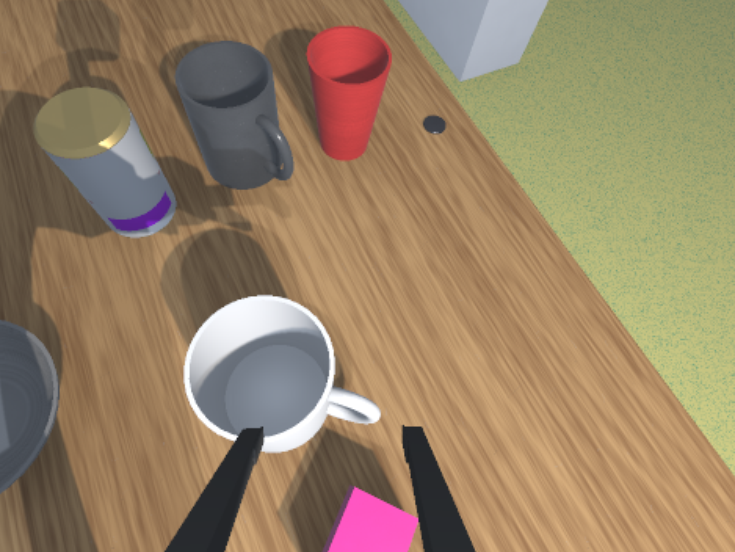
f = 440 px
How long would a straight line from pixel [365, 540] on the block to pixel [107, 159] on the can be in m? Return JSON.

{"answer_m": 0.316}

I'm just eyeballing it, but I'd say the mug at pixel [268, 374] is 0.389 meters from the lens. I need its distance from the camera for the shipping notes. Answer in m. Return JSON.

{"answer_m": 0.367}

